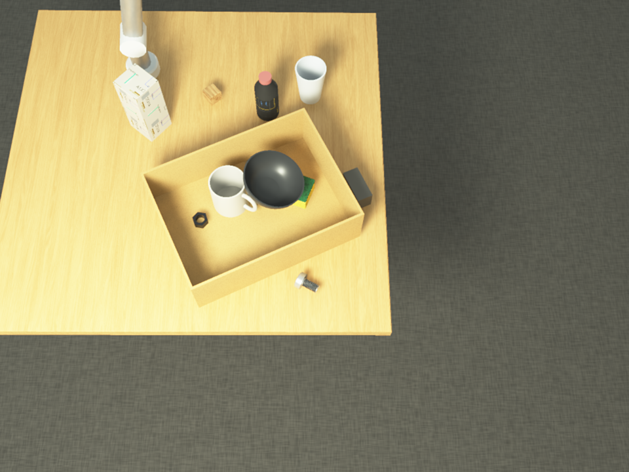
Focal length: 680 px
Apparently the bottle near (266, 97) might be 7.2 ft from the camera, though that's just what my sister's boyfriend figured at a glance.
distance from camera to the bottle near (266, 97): 5.3 ft
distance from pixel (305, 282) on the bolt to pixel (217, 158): 1.2 ft
